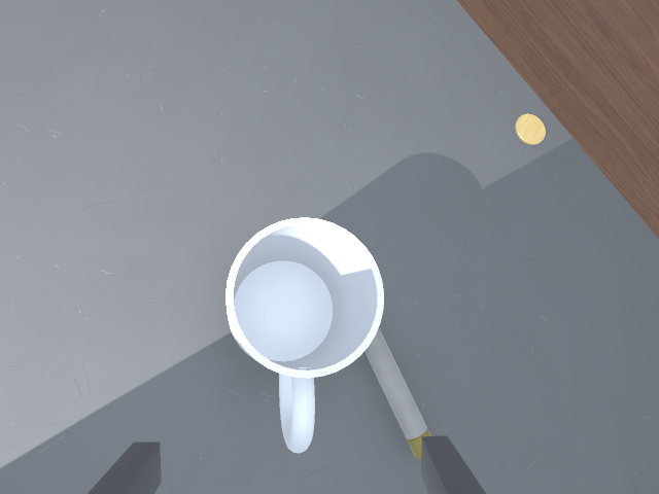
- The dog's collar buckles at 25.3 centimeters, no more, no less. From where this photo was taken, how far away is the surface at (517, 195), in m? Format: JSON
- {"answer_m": 0.33}
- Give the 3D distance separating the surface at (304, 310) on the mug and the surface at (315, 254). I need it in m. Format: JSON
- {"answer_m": 0.046}
